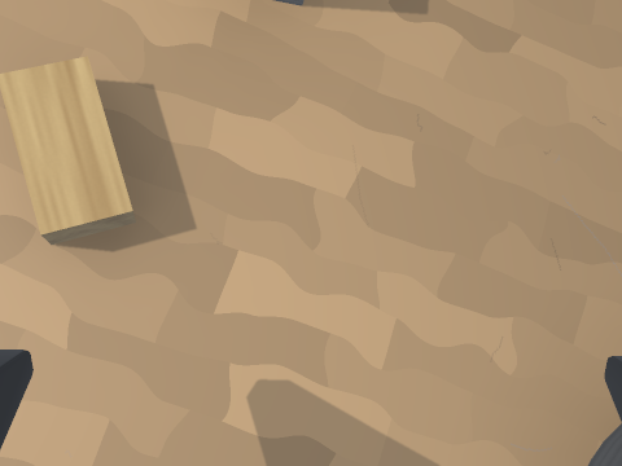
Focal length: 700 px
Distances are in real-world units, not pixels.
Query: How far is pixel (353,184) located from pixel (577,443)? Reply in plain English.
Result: Around 0.093 m, point to point.
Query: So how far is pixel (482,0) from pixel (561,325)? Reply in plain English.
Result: Close to 0.098 m.
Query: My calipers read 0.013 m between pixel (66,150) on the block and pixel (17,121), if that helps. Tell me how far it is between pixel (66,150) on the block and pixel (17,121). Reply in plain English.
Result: No need to estimate: it's 0.013 m.
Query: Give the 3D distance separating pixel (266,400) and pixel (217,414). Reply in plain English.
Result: It comes to 0.013 m.
